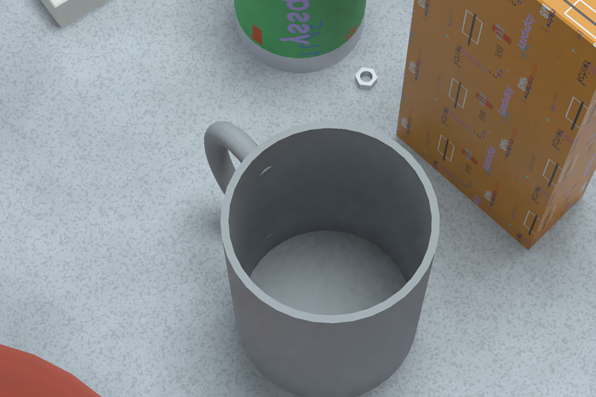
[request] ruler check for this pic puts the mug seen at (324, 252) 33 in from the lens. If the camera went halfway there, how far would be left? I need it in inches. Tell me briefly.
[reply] Going by the figure you gave, it's 16.5 in.
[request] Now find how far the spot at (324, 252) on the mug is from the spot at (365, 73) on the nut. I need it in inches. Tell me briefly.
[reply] Straight line: 5.3 in.
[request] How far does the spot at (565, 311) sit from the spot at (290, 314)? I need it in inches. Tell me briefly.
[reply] It comes to 9.3 in.
